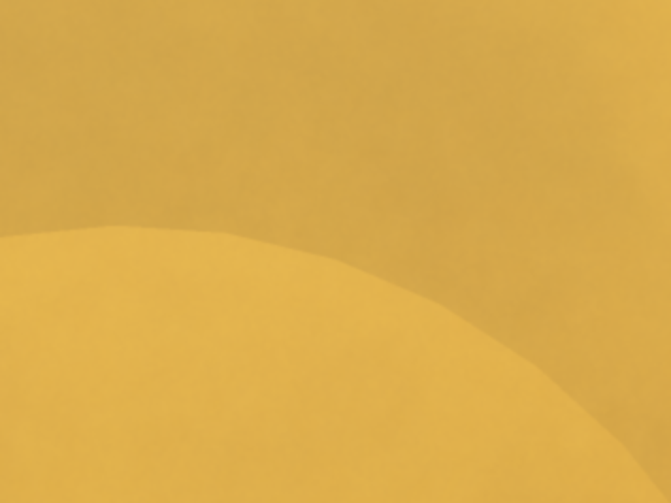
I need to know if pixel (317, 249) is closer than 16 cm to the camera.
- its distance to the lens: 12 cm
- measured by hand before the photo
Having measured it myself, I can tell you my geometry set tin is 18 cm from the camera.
yep
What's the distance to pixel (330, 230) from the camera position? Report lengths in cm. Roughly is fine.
12 cm
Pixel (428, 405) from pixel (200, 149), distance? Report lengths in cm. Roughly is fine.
3 cm
